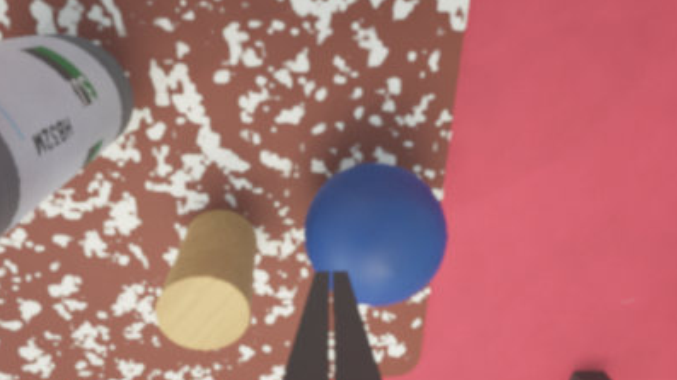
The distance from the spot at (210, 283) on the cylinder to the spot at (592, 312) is 8 inches.
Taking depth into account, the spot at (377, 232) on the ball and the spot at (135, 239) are 5 inches apart.
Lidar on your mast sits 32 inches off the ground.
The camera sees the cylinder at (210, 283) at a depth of 6 inches.
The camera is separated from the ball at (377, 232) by 6 inches.
